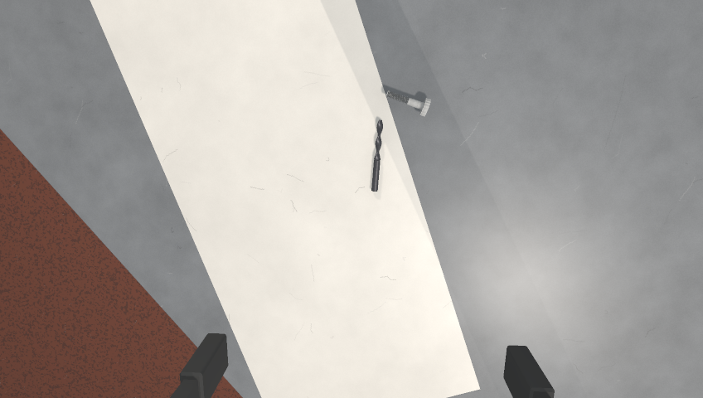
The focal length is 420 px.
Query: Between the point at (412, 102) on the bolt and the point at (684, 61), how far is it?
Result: roughly 21.3 cm
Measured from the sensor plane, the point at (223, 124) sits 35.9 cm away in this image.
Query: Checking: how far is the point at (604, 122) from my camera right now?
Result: roughly 33.9 cm
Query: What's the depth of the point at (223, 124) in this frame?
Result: 35.9 cm
